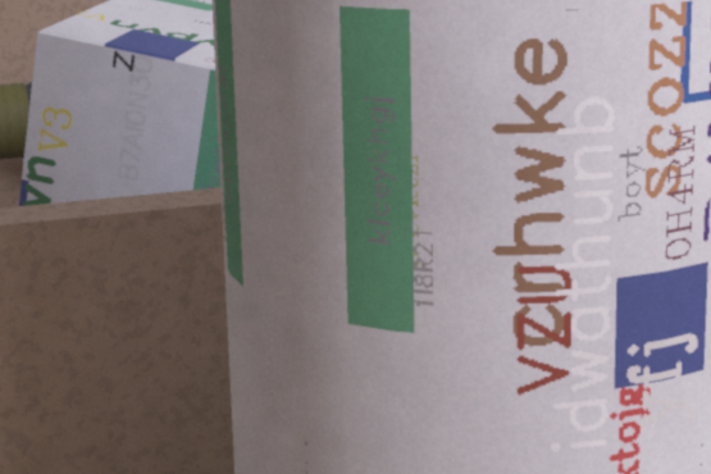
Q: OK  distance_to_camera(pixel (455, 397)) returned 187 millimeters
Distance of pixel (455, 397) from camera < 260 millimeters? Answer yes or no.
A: Yes.
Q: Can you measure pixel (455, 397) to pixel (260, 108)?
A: The vector from pixel (455, 397) to pixel (260, 108) has a length of 40 millimeters.
